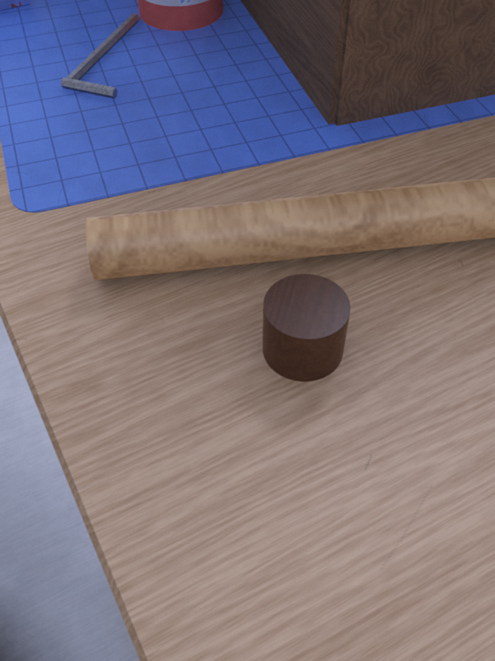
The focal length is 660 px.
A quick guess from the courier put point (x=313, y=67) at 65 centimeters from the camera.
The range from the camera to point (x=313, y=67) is 34.1 centimeters.
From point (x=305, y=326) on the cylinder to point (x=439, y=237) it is 8.4 centimeters.
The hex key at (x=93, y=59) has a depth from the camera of 37.7 centimeters.
